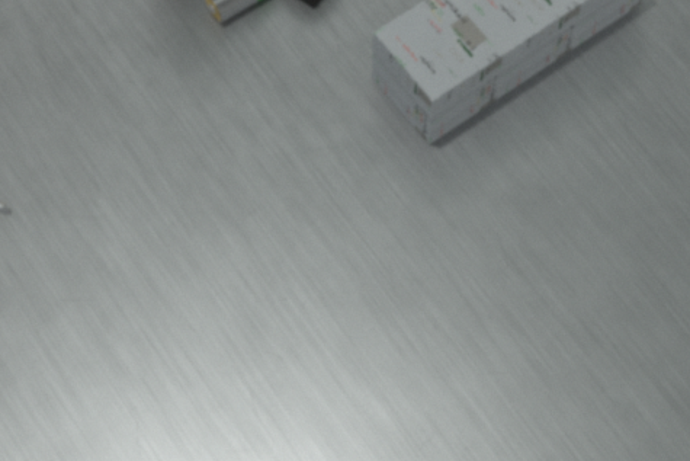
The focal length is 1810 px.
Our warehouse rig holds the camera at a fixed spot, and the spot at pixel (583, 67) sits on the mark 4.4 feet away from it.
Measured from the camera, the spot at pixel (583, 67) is 4.4 feet away.
